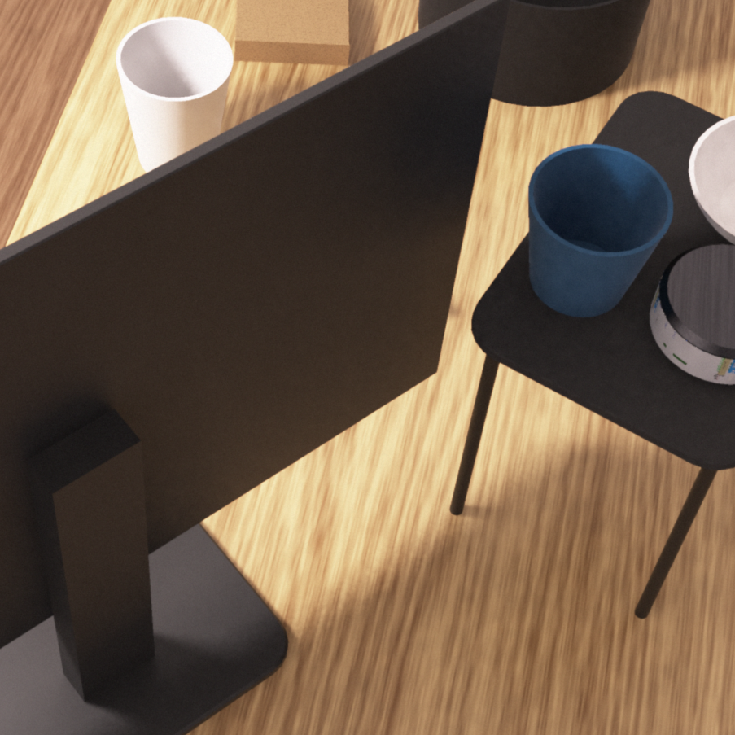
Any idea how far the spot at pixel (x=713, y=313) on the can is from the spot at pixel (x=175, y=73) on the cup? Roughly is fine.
About 55 centimetres, straight-line.
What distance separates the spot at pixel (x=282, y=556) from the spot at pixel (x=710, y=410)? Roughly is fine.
Around 34 centimetres.
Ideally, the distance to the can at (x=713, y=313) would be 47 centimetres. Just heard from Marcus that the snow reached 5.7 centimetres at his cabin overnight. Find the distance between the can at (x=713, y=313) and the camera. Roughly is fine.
Depth: 98 centimetres.
